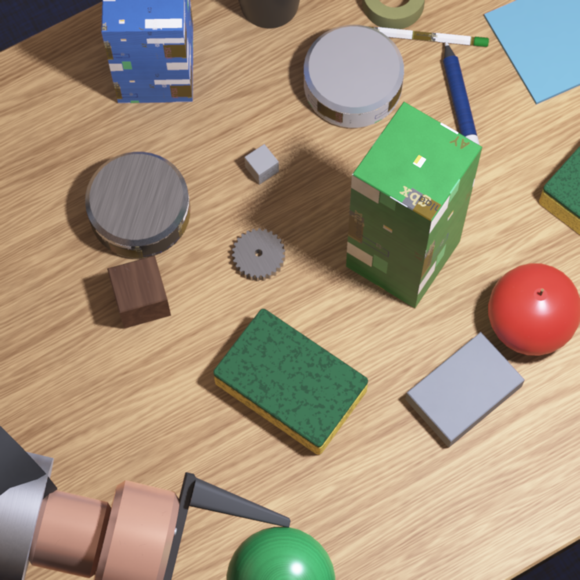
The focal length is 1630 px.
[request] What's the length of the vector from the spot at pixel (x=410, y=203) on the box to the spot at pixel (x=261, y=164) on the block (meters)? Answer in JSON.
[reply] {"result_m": 0.226}
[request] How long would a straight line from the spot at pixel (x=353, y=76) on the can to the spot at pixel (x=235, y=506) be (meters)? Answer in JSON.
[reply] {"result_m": 0.509}
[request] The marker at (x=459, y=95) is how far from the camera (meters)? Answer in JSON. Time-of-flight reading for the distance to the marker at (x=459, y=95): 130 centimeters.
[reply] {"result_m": 1.3}
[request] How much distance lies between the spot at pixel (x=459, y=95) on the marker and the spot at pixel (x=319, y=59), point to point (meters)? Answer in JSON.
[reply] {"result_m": 0.116}
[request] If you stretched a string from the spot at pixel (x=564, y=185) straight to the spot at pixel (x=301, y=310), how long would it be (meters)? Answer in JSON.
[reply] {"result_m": 0.223}
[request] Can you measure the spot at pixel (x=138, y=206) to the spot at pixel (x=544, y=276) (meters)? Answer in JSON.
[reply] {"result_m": 0.311}
